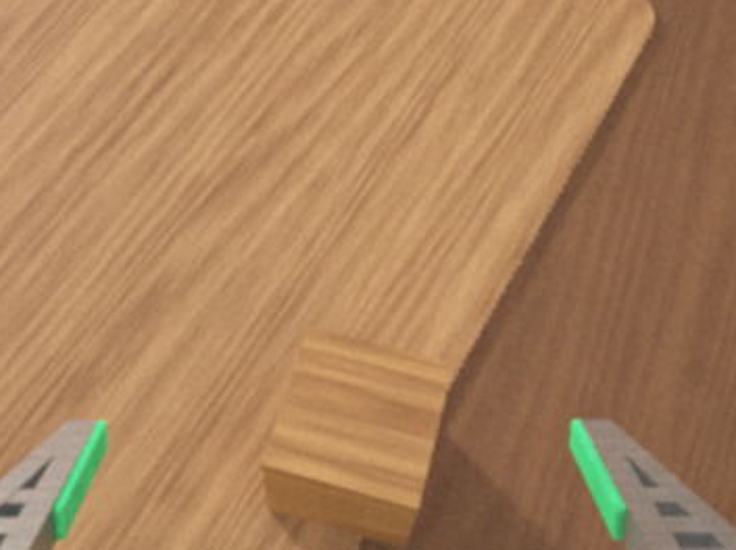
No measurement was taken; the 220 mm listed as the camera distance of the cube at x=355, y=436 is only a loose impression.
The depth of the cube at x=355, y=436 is 176 mm.
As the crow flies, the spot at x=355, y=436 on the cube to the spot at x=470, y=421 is 41 mm.
